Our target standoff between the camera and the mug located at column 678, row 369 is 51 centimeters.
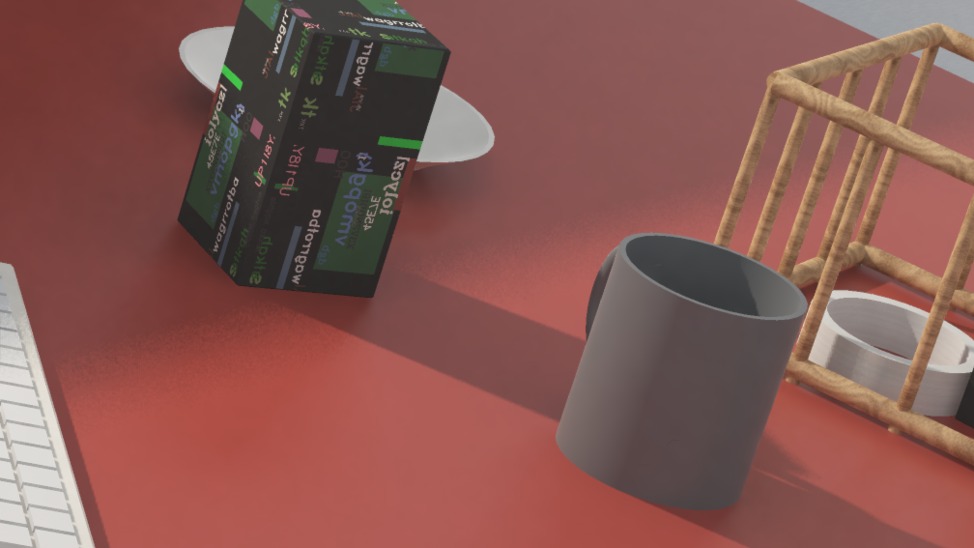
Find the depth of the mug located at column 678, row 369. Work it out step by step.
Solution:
Actual span ≈ 8.7 cm
Endpoints: (587, 339), (772, 404)
Apparent span = sqrt((772 - 587)^2 + (404 - 339)^2) = 196 px
Focal length ≈ 4280 px
Distance from the camera = focal length * actual span / apparent span = 4280 * 8.7 / 196 = 190.0 cm
